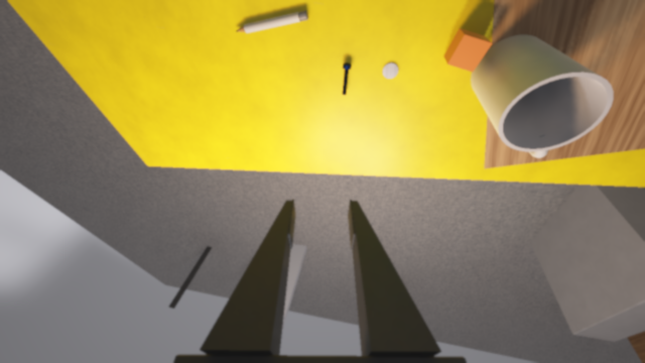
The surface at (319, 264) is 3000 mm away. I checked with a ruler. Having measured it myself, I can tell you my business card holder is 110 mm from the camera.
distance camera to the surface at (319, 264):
3000 mm
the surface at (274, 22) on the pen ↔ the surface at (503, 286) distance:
3156 mm
